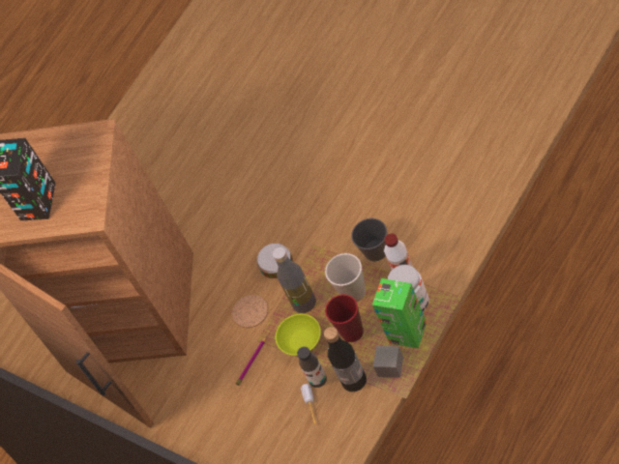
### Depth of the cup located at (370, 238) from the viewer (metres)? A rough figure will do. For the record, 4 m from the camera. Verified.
4 m

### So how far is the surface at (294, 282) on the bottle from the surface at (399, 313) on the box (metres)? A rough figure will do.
around 0.3 m

